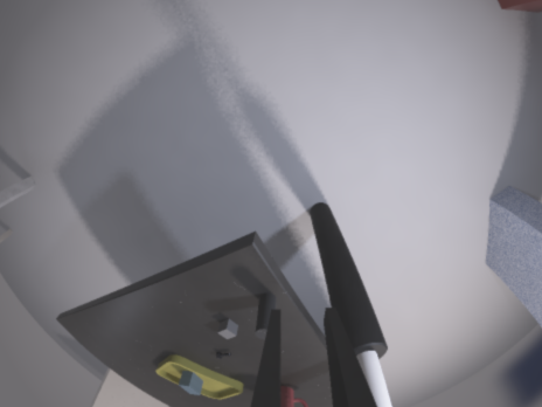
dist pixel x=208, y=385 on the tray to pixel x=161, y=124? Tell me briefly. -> approx 91.6 centimetres
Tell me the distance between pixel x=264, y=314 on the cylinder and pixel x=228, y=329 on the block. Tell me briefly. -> Around 8.9 centimetres, point to point.
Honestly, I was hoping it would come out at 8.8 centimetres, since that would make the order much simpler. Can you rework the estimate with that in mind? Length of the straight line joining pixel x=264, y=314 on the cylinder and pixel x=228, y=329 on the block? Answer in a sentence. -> That's roughly 8.9 centimetres.
